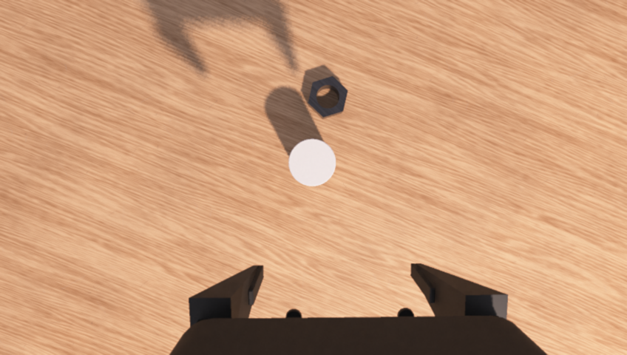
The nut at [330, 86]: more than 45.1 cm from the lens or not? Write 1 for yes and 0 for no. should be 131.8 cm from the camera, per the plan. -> 0
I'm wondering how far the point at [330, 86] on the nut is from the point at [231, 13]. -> 11.4 cm.
